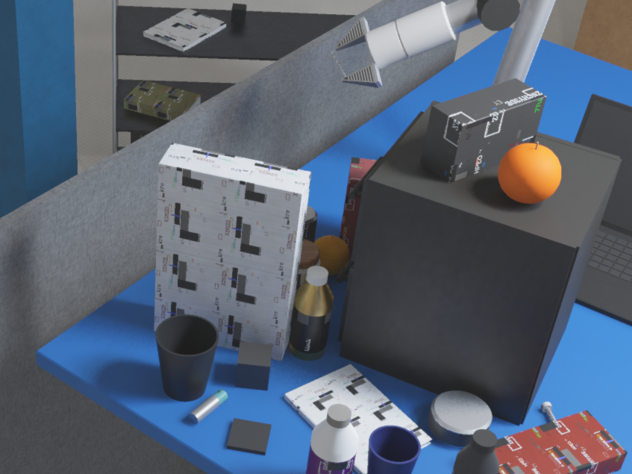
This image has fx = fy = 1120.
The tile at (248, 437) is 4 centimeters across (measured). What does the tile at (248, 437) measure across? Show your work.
True span: about 4.0 cm (as stated)
No estimate is needed, so the answer is 4.0 cm.
